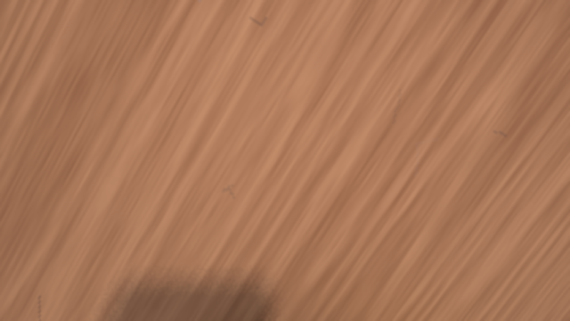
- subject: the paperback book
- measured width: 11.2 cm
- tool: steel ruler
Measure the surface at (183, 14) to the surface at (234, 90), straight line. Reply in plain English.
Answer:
approx 2.6 cm
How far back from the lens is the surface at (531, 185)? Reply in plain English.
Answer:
11.2 cm or so.
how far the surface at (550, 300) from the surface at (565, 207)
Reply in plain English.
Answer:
About 3.2 cm apart.
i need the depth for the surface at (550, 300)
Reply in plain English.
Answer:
It's about 11.8 cm away.
